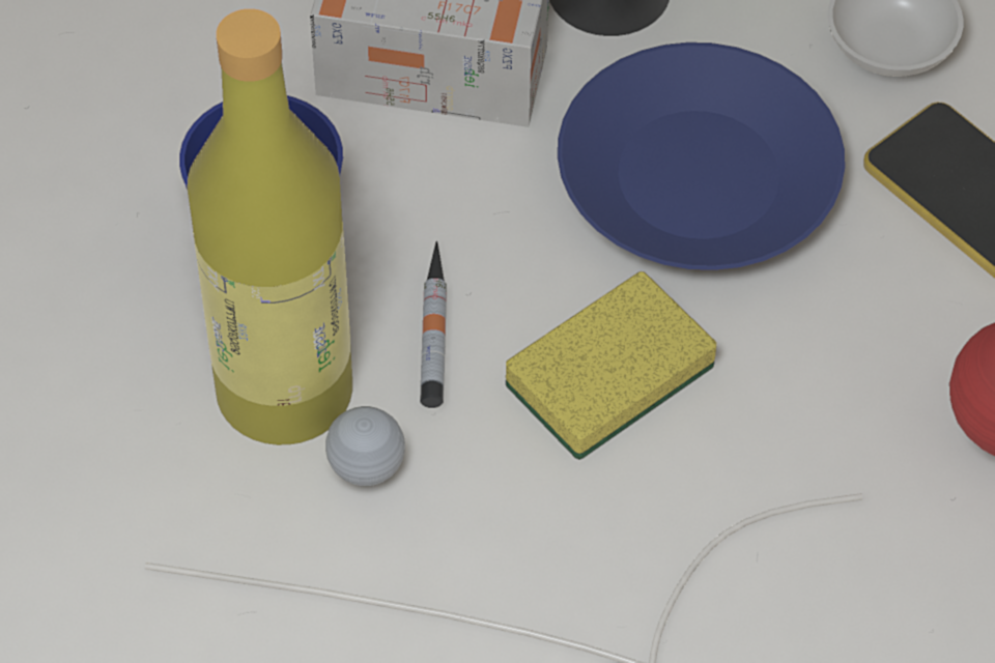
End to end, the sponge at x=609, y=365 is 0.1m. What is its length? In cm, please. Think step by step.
True size = 10.0 cm (given)
No estimate is needed, so the answer is 10.0 cm.
